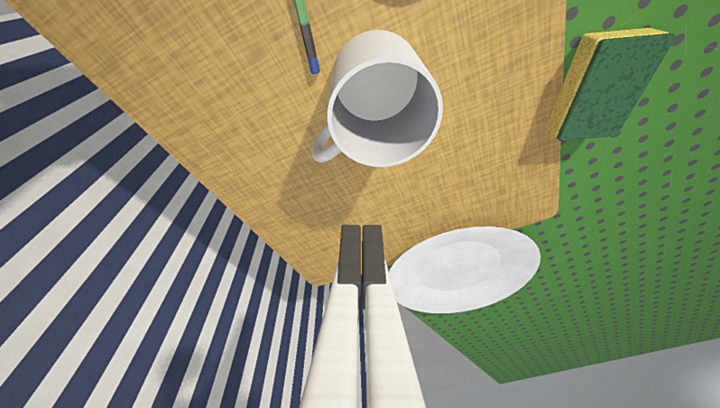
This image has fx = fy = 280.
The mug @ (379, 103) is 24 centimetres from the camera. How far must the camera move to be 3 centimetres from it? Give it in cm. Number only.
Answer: 21
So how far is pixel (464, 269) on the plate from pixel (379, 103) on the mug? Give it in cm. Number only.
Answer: 29
